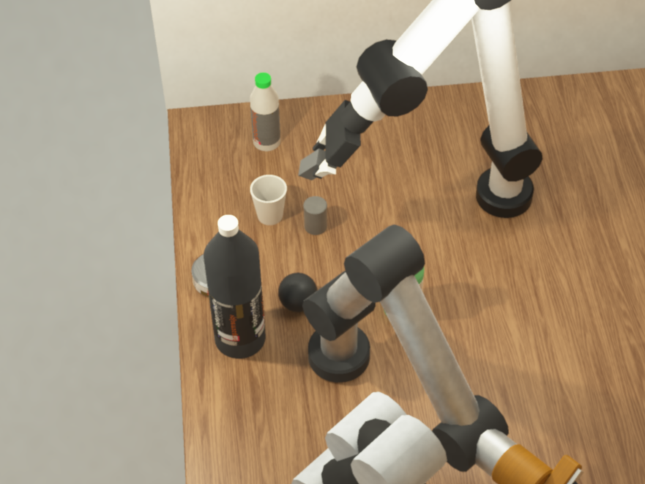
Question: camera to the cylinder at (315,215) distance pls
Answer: ~7.6 feet

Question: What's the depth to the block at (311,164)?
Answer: ~6.9 feet

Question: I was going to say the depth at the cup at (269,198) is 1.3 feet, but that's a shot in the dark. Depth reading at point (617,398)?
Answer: ~7 feet

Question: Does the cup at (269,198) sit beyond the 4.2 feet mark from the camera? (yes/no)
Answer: yes

